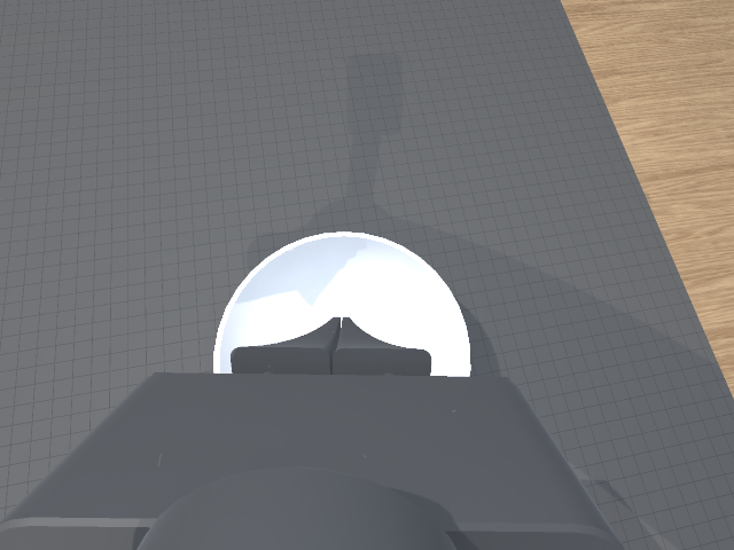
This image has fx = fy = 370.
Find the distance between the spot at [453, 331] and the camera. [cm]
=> 22.5
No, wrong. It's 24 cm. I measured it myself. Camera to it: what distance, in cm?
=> 24
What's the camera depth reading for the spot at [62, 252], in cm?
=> 27.8
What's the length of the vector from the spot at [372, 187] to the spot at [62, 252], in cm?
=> 24.5
